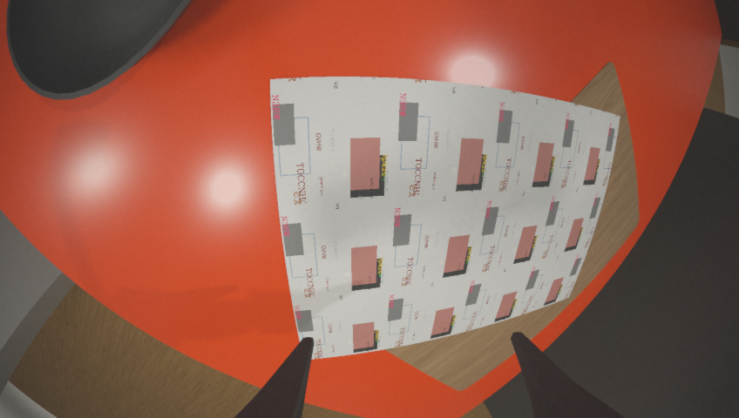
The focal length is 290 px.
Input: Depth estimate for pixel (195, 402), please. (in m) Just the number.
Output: 1.469
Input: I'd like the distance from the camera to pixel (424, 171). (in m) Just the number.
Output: 0.176
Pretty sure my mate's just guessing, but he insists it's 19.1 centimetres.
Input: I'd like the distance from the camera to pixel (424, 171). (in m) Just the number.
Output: 0.176
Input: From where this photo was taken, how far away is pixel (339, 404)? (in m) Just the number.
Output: 0.26
